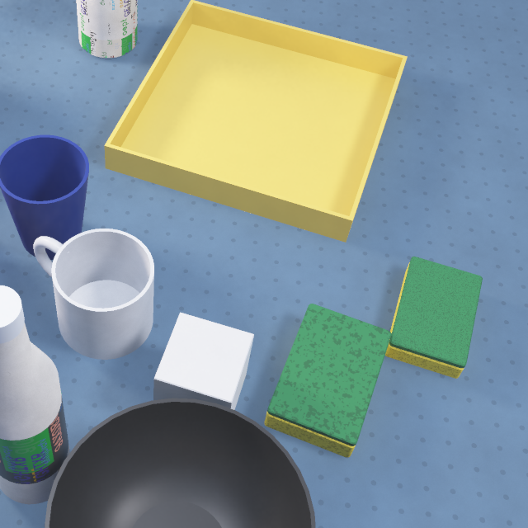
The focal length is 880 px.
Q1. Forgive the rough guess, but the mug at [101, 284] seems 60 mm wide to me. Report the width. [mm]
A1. Around 80 mm, I'd say.

